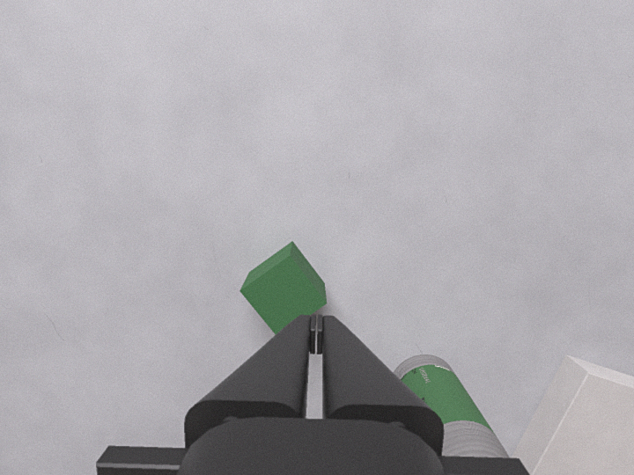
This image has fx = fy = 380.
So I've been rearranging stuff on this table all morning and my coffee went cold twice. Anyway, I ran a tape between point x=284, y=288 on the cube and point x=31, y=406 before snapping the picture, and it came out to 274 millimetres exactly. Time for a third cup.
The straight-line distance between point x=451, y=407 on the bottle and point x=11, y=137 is 390 millimetres.
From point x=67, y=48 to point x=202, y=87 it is 103 millimetres.
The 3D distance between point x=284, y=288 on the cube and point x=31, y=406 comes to 274 millimetres.
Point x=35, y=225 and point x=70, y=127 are 87 millimetres apart.
